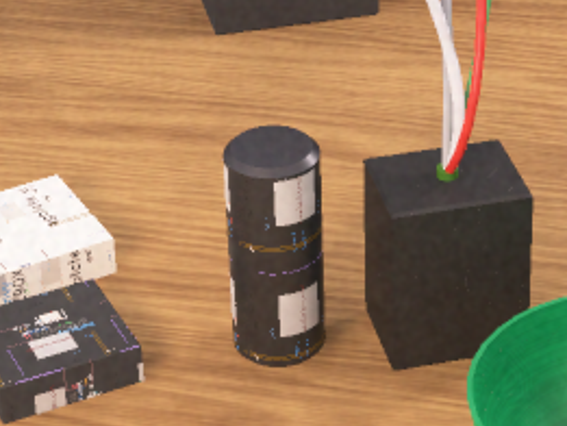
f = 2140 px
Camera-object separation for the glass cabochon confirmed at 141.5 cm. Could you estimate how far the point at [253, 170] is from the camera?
115.5 cm.
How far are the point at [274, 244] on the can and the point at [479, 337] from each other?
Around 13.5 cm.
